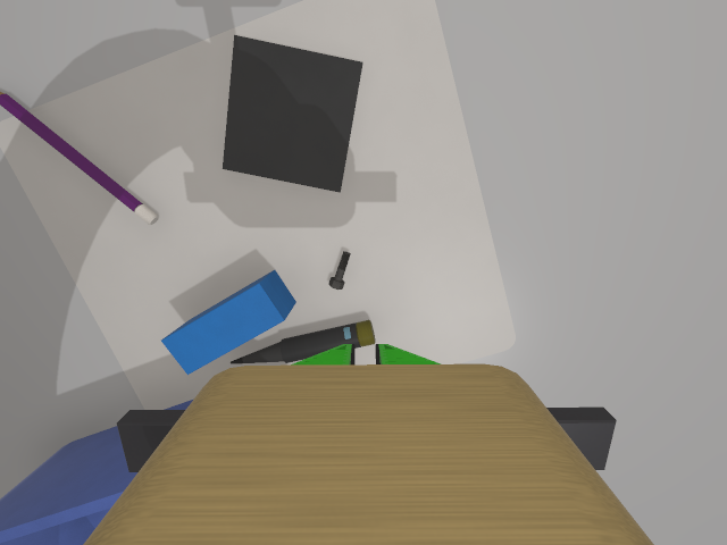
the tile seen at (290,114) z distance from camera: 21.4 cm.
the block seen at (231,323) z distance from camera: 21.3 cm.
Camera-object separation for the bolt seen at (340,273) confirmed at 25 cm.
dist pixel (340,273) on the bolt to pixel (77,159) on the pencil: 19.9 cm.
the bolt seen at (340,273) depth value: 25 cm.
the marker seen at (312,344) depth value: 25.3 cm.
